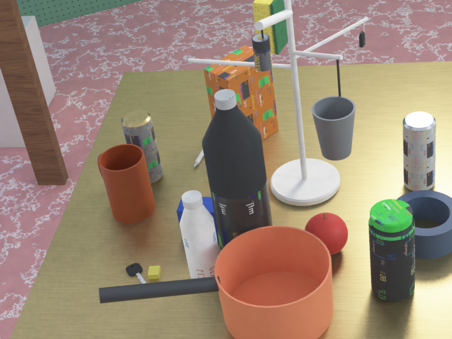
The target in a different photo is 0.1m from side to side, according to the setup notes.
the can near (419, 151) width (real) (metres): 0.05
